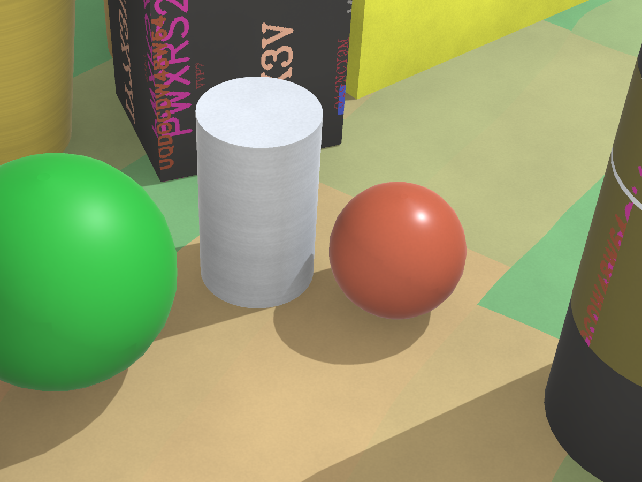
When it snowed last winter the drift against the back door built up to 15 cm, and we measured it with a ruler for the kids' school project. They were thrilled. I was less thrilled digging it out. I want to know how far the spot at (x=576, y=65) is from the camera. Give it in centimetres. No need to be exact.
46

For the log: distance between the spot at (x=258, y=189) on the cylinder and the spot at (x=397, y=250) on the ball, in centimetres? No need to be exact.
4

